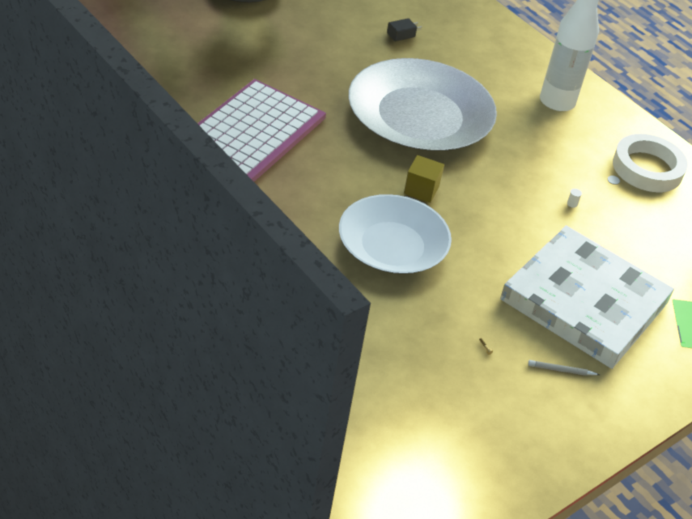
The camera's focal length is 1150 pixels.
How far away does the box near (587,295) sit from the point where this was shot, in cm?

147.3 cm.

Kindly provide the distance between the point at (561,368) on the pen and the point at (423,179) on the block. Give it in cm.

34.2 cm.

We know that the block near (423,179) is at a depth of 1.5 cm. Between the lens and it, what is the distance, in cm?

I think there's been a mix-up: it looks like 158.8 cm, not 1.5 cm.

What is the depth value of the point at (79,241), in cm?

103.4 cm.

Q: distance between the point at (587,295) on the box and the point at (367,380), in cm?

32 cm.

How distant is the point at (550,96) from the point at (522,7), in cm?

162.5 cm.

